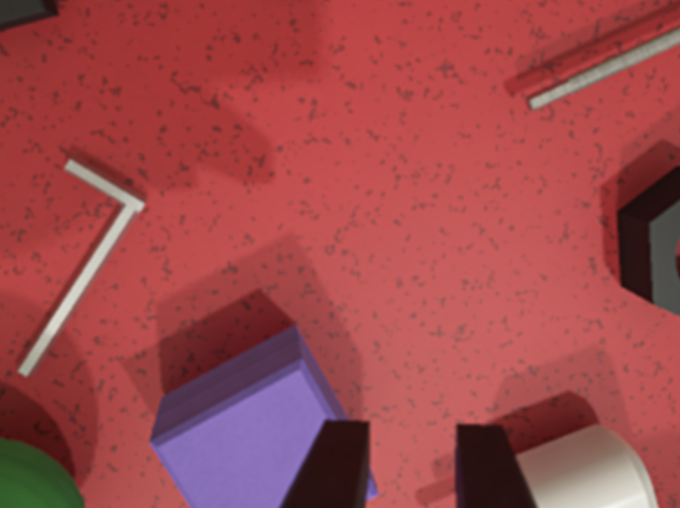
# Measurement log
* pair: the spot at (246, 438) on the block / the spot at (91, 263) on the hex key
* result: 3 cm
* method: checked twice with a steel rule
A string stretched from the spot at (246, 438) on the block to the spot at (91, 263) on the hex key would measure 3 cm.
